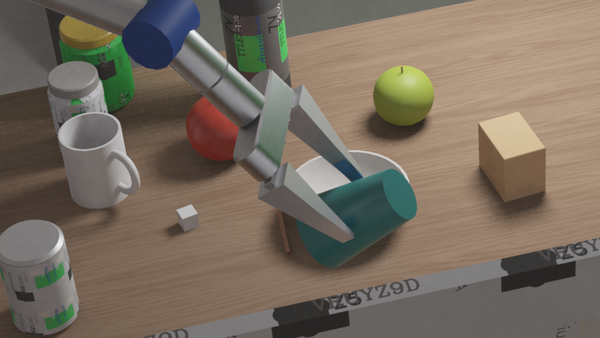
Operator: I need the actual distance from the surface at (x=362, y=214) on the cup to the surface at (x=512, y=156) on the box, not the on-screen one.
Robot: Just about 0.27 m.
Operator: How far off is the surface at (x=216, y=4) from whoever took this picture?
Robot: The surface at (x=216, y=4) sits about 3.9 m away.
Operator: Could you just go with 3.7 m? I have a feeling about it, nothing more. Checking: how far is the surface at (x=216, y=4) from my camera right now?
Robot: Maybe 3.9 m.
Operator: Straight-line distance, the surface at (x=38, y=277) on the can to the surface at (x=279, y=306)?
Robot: About 0.26 m, straight-line.
